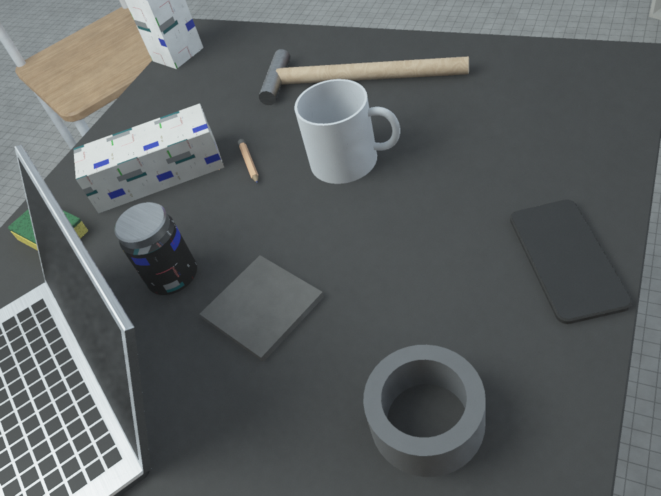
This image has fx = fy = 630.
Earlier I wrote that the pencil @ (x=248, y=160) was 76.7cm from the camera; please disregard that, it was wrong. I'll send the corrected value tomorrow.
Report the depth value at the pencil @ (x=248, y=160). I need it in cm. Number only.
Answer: 88.1
